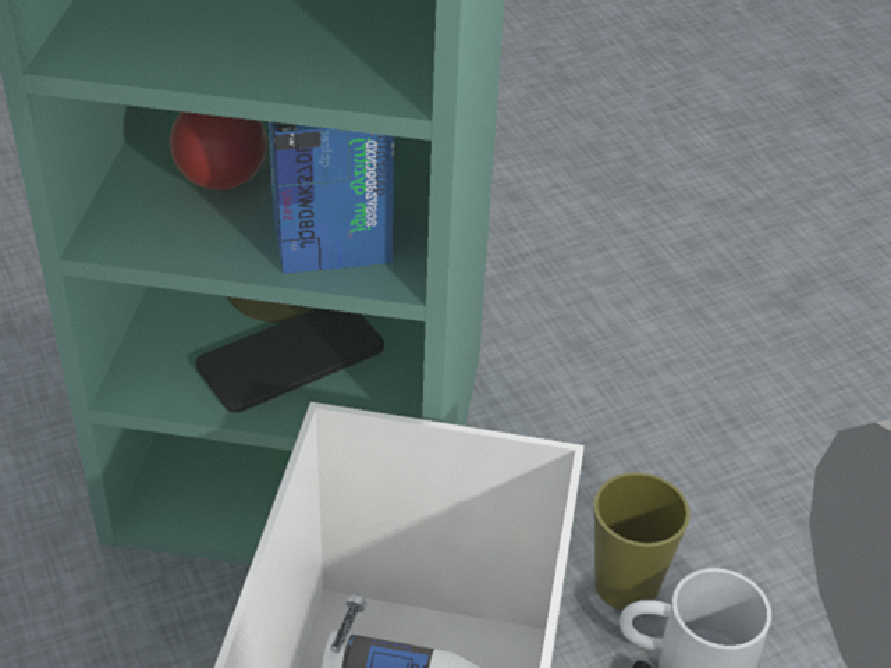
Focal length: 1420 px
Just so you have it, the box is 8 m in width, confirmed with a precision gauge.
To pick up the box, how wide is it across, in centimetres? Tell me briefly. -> I think there's been a mix-up: it looks like 8 cm, not 8 m.
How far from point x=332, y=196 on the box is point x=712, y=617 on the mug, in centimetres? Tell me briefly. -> 47.7 cm
